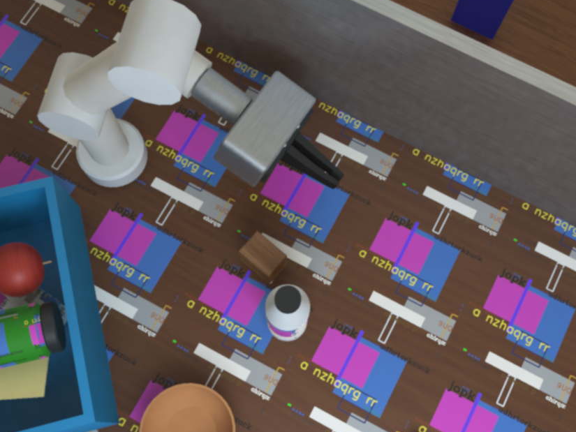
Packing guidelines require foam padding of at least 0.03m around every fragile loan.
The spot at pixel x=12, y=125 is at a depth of 1.01m.
